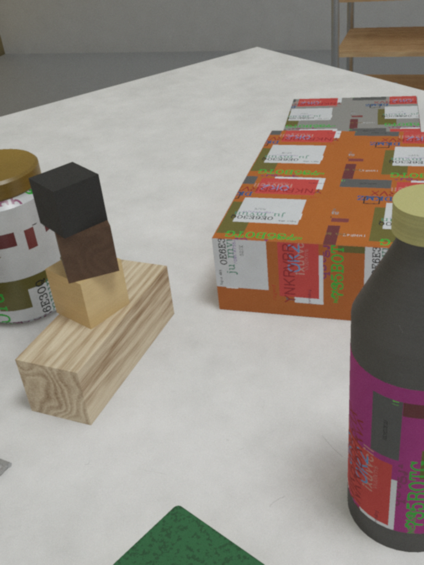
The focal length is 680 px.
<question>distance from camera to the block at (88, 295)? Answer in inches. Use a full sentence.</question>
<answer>The block at (88, 295) is at a depth of 17.3in.</answer>
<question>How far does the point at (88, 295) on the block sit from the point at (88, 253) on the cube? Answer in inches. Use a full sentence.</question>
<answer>The Euclidean distance from the point at (88, 253) on the cube to the point at (88, 295) on the block measures 1.2in.</answer>
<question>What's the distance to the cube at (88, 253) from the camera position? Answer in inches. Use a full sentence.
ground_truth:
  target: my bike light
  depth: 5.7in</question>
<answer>Relative to the camera, the cube at (88, 253) sits at a depth of 16.8in.</answer>
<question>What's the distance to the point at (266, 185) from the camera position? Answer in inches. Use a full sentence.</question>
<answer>In camera coordinates, the point at (266, 185) has a depth of 22.2in.</answer>
